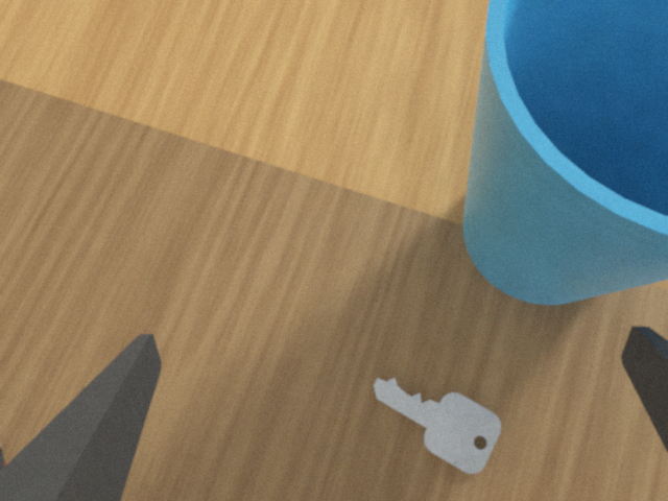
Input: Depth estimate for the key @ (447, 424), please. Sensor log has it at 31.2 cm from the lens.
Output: 31.2 cm
